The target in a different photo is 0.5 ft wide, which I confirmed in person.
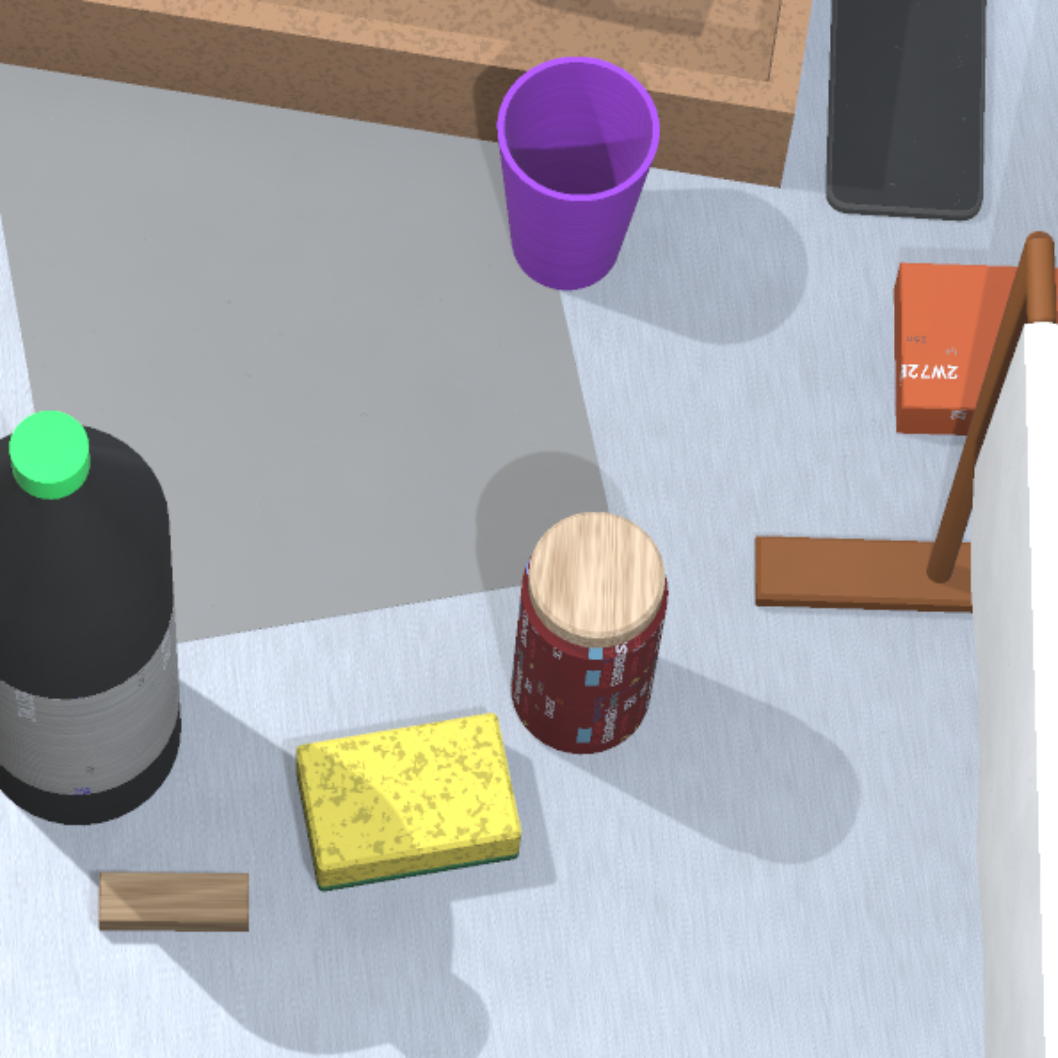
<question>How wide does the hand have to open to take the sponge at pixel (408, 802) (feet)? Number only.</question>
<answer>0.2</answer>
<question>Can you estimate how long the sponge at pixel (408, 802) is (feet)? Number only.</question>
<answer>0.3</answer>
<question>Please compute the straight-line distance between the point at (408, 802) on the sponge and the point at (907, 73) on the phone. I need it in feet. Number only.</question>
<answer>1.4</answer>
